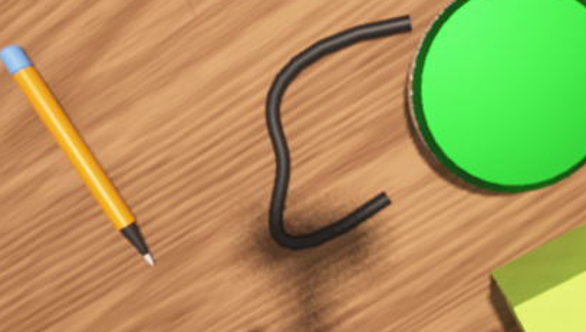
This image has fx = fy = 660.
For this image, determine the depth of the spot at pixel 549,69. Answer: 25.5 centimetres
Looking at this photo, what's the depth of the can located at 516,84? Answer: 25.7 centimetres
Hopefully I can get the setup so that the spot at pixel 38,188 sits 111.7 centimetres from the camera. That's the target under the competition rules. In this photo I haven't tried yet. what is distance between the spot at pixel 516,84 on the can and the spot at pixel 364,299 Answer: 12.2 centimetres
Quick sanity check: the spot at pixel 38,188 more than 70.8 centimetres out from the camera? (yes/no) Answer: no
